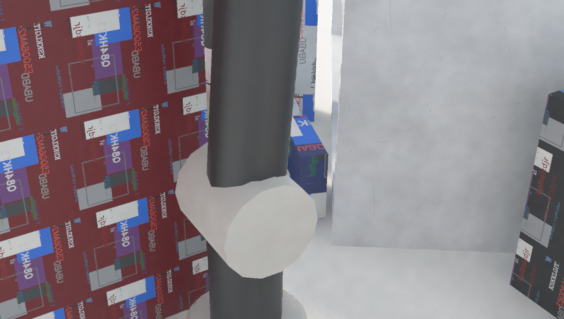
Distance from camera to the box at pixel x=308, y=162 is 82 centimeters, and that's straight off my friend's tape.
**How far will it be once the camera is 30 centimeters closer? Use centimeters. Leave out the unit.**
52

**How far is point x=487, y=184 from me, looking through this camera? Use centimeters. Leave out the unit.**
76.9

